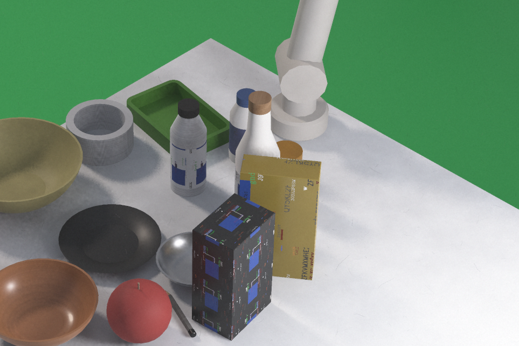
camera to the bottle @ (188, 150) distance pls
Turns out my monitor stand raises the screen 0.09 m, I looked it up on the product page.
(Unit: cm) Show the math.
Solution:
Real size ≈ 5.1 cm
Endpoints: (170, 147), (206, 147)
Apparent size = 206 - 170 = 36 px
Focal length ≈ 1540 px
Depth = focal length · real size / apparent size = 1540 · 5.1 / 36 = 218.2 cm
